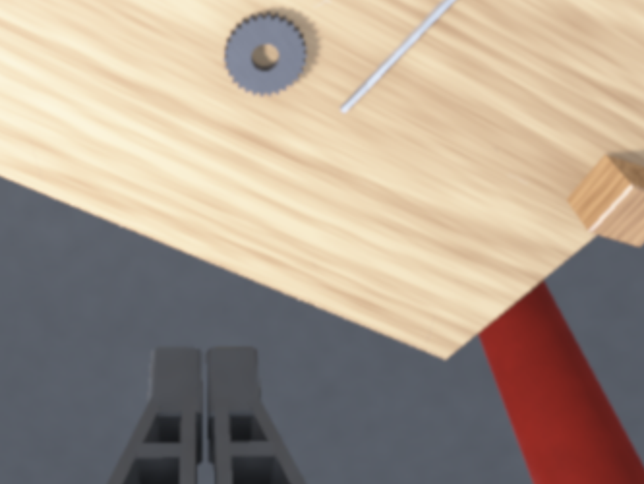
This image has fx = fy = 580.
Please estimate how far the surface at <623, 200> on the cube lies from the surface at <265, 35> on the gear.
That's roughly 193mm.
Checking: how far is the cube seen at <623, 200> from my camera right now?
320mm, roughly.
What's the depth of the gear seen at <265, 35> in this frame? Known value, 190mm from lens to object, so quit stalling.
Using the given value, 190mm.
